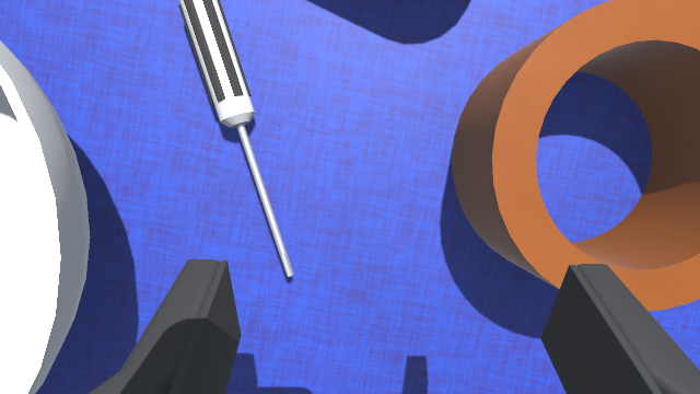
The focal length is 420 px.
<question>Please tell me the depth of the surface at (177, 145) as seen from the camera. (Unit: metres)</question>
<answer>0.182 m</answer>
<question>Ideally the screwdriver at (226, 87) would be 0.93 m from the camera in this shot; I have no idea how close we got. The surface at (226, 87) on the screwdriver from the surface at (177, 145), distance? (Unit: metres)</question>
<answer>0.037 m</answer>
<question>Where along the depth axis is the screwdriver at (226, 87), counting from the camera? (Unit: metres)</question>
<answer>0.166 m</answer>
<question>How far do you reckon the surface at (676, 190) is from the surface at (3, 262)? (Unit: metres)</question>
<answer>0.282 m</answer>
